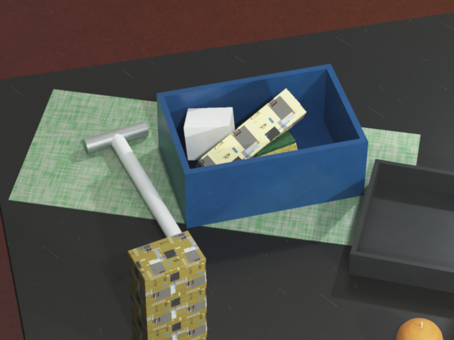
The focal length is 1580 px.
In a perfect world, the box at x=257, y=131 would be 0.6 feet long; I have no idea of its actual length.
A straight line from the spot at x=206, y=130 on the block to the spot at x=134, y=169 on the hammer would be 0.5 feet long.
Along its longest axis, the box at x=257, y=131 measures 0.5 feet.
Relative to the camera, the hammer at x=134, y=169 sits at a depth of 8.5 feet.
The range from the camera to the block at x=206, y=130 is 8.4 feet.
